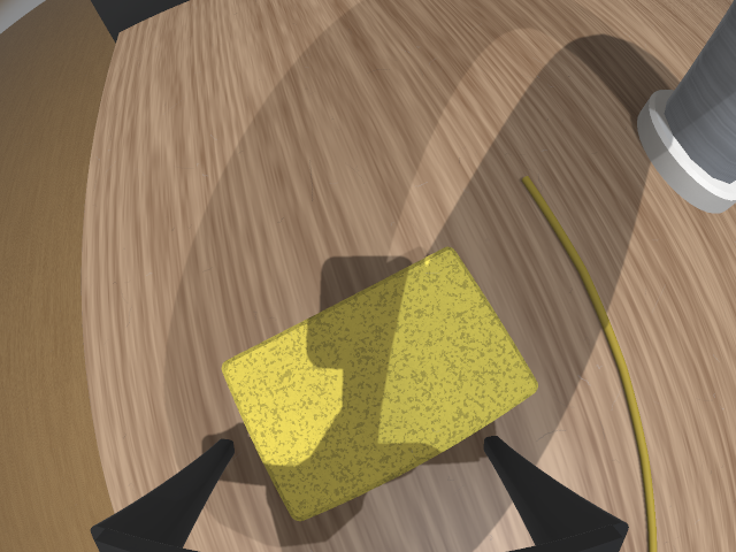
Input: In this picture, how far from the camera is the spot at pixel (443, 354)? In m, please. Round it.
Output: 0.12 metres
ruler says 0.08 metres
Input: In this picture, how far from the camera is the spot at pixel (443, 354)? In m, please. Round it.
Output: 0.08 metres
